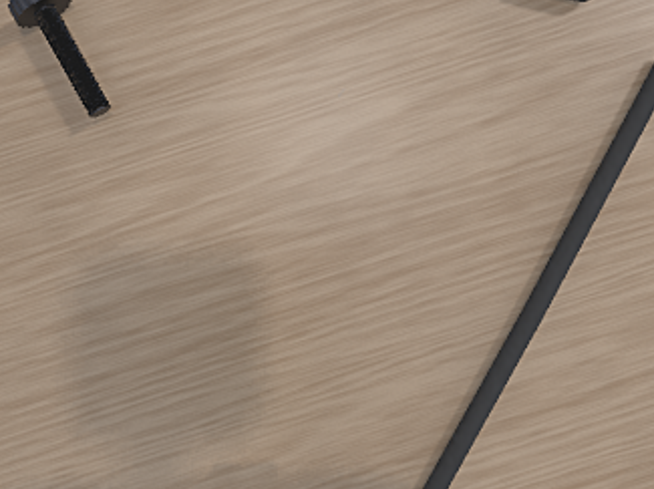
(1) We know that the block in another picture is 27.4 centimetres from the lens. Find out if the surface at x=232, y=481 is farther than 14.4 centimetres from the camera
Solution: yes
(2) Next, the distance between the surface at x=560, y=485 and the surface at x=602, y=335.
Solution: 3.9 centimetres
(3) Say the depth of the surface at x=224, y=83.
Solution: 17.7 centimetres
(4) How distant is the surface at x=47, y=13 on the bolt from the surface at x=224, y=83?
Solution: 4.5 centimetres
